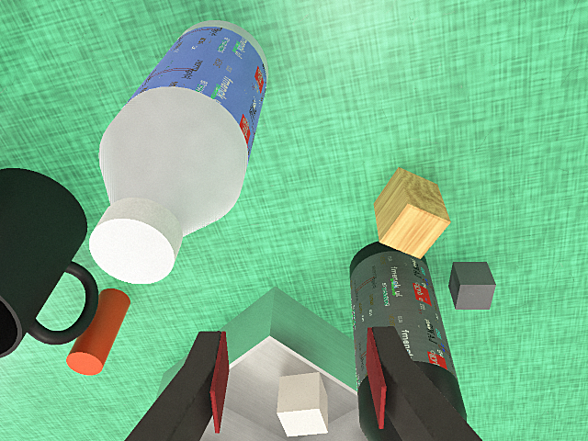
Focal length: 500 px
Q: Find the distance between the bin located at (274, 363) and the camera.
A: Approximately 19.6 inches.
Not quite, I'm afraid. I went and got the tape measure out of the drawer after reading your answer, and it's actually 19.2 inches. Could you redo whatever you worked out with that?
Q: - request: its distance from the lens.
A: 19.2 inches, as you mentioned.
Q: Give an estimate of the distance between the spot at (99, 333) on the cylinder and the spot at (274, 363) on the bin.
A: Straight line: 6.7 inches.
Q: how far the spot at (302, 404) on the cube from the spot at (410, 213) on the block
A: I get 9.5 inches.
